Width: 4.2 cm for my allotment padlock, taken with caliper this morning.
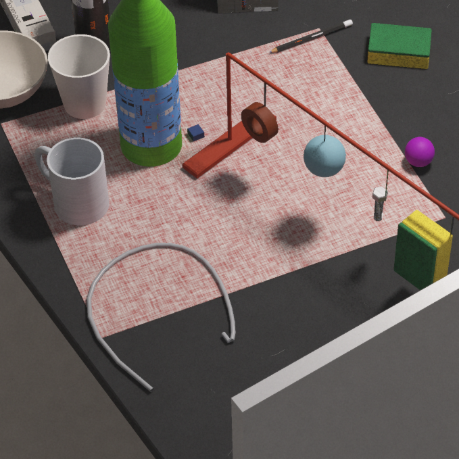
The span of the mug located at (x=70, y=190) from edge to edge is 8 cm.
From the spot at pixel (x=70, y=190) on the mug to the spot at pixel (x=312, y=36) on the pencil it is 50 cm.
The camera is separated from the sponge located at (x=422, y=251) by 198 cm.
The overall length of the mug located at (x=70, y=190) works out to 12 cm.
